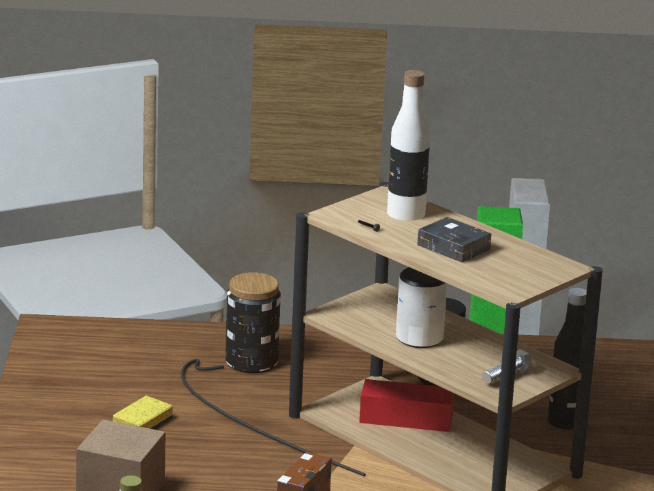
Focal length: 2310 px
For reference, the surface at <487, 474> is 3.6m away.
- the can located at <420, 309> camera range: 3.6m
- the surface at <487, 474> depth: 3.6m
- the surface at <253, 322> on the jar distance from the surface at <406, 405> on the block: 0.3m
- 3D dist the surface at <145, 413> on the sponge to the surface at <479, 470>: 0.5m
